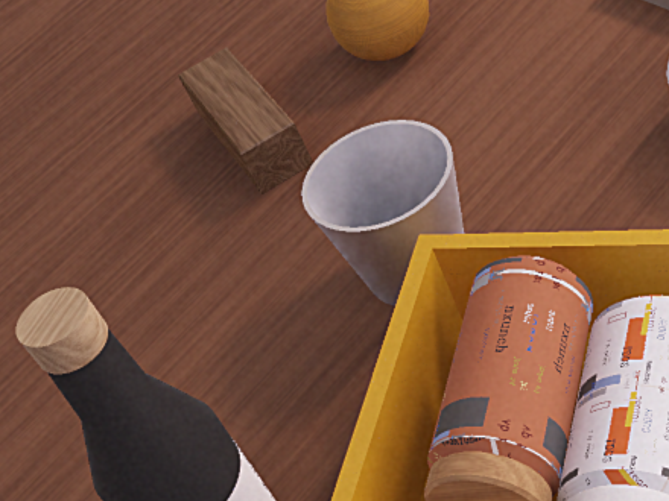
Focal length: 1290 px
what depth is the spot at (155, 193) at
around 940 mm
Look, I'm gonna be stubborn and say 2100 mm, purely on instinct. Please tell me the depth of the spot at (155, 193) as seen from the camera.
around 940 mm
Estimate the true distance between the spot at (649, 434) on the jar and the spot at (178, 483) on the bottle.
around 206 mm
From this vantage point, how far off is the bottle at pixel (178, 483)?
around 552 mm
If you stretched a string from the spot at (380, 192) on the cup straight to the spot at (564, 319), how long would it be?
around 208 mm
